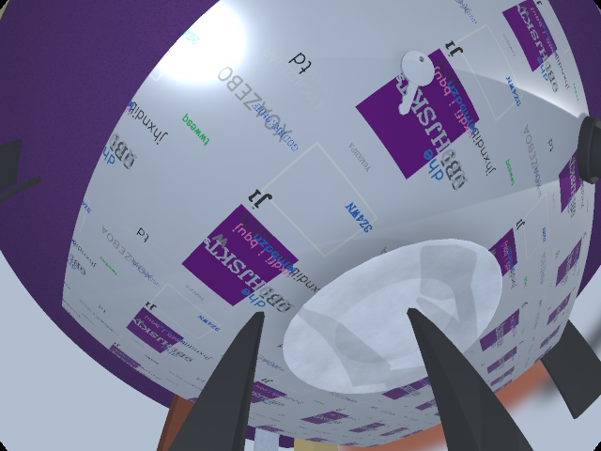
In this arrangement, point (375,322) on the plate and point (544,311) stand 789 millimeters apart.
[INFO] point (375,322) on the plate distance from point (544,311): 789 millimeters
